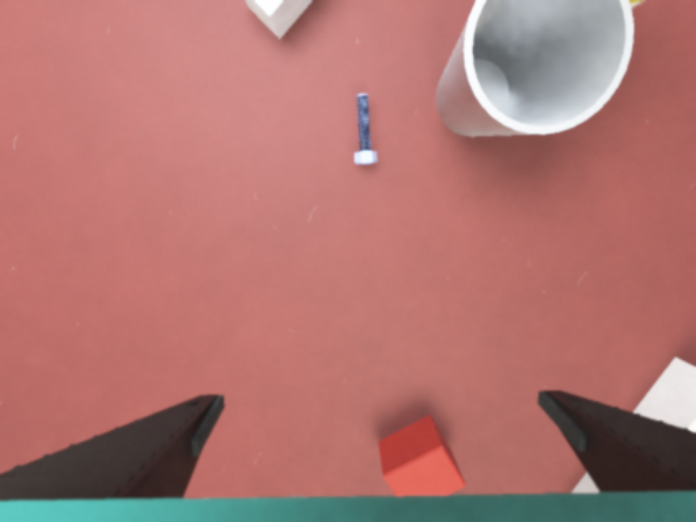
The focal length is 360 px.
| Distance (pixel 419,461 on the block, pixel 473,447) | 67 millimetres. |
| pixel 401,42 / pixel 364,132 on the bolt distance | 61 millimetres. |
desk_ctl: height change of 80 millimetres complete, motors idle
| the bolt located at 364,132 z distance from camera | 232 millimetres. |
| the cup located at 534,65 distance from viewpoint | 204 millimetres. |
